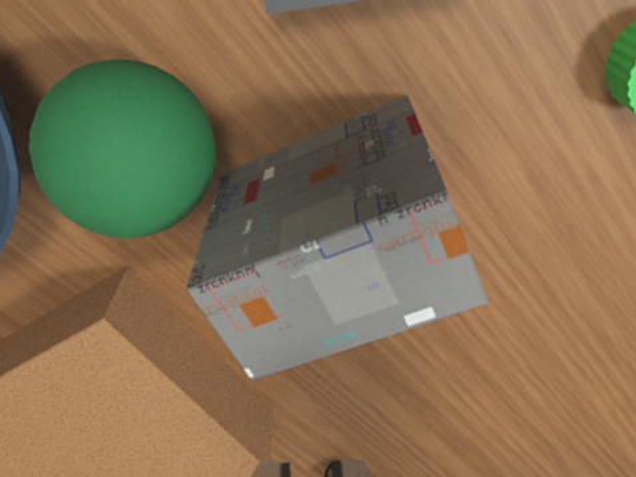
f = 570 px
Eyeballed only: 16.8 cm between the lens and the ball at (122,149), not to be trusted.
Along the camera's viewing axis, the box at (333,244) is 17.7 cm out.
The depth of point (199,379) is 29.2 cm.
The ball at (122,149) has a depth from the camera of 18.5 cm.
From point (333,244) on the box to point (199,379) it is 15.1 cm.
